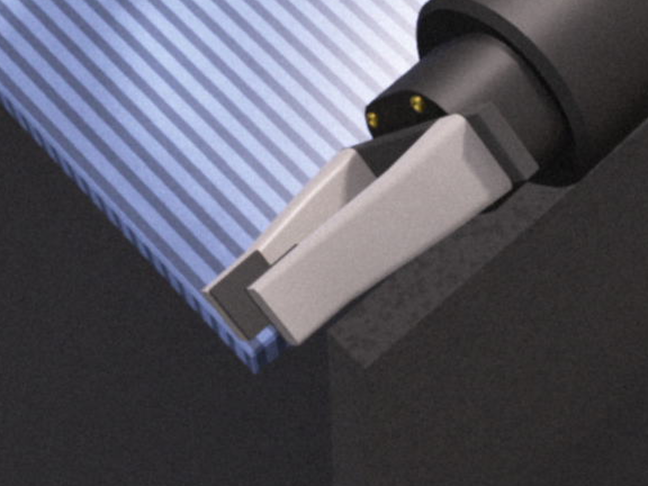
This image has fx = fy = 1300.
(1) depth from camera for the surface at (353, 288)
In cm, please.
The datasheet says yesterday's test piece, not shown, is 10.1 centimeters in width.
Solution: around 35.1 centimeters
